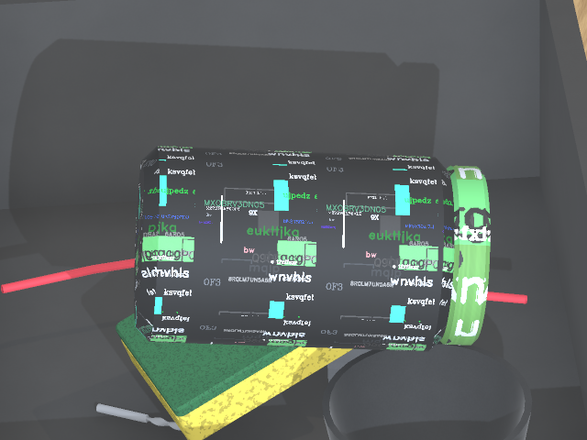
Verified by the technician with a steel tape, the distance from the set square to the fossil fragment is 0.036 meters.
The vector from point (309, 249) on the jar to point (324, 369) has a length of 0.19 meters.
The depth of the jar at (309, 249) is 1.43 meters.
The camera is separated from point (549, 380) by 1.6 meters.
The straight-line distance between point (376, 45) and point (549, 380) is 0.2 meters.
